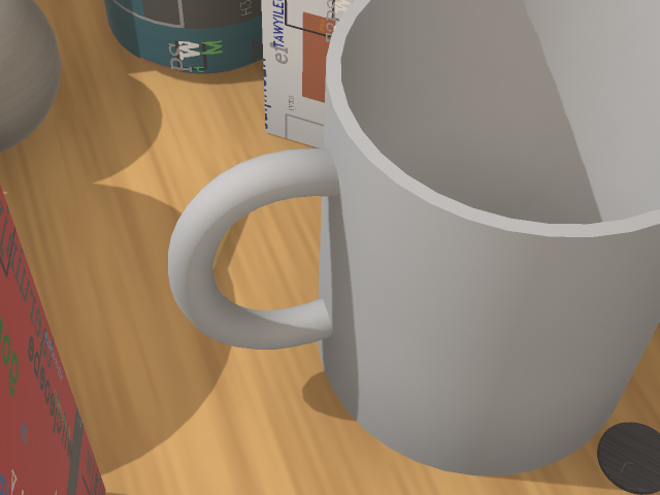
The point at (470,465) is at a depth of 24.8 cm.
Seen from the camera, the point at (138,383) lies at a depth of 26.5 cm.
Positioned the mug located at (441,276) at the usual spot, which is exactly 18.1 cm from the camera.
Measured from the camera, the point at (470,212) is 16.7 cm away.
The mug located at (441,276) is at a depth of 18.1 cm.
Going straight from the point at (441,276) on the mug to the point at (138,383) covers 9.9 cm.
